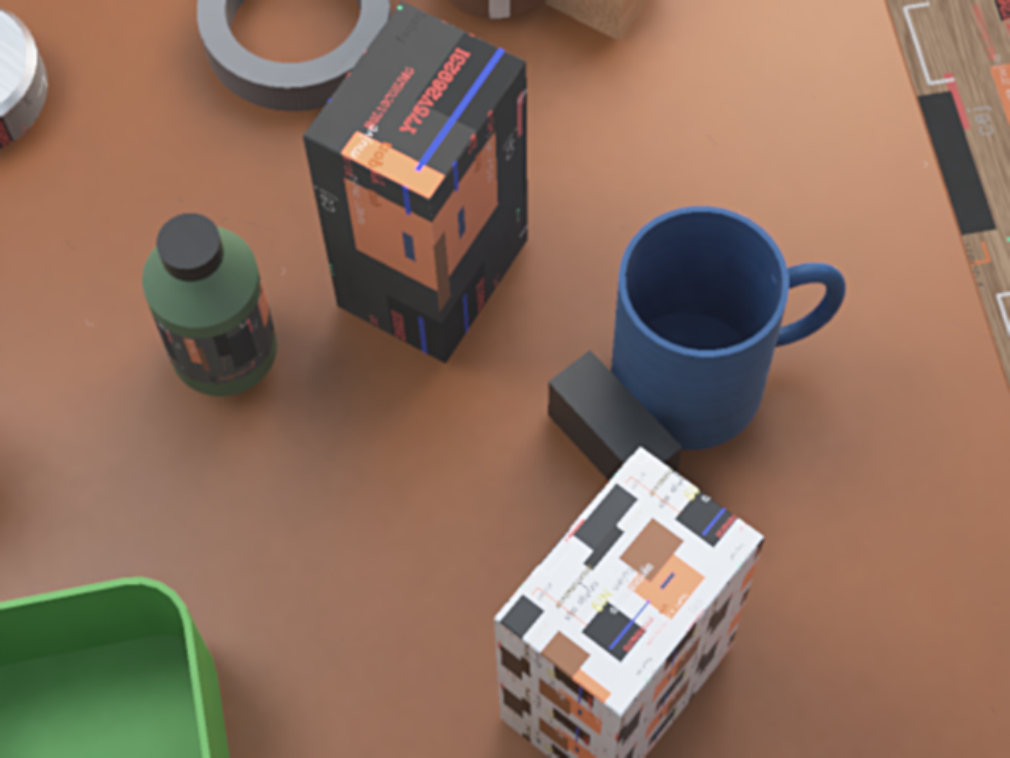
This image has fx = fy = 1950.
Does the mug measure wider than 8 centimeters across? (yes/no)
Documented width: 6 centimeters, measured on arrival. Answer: No.
